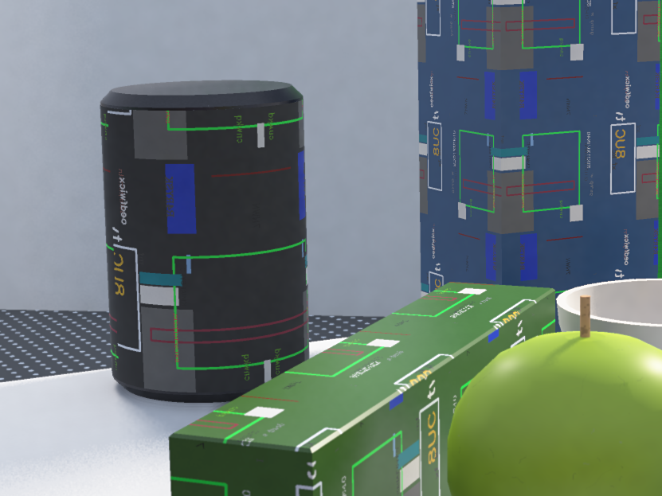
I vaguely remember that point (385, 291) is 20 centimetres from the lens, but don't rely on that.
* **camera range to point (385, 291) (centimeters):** 396
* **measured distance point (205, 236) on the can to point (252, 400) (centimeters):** 17
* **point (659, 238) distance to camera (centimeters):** 209
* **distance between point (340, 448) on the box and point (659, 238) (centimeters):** 173
